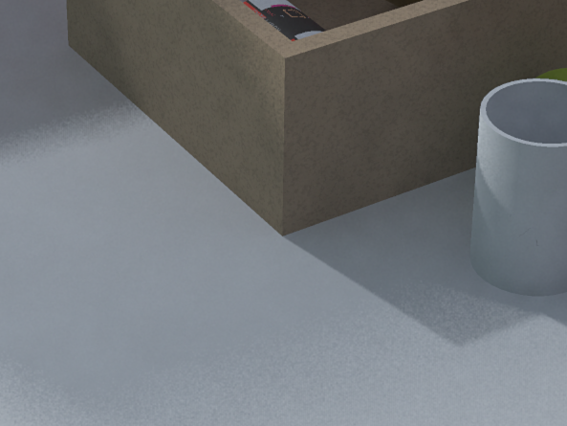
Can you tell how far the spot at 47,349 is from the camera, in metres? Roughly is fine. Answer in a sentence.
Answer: The camera sees the spot at 47,349 at a depth of 1.3 metres.
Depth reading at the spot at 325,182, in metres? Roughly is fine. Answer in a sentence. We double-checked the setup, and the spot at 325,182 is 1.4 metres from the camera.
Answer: The distance between the lens and the spot at 325,182 is 1.4 metres.
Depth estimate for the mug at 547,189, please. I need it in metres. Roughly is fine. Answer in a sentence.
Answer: The scene depth at the mug at 547,189 is 1.3 metres.
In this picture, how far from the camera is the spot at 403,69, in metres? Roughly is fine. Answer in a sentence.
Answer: The scene depth at the spot at 403,69 is 1.4 metres.
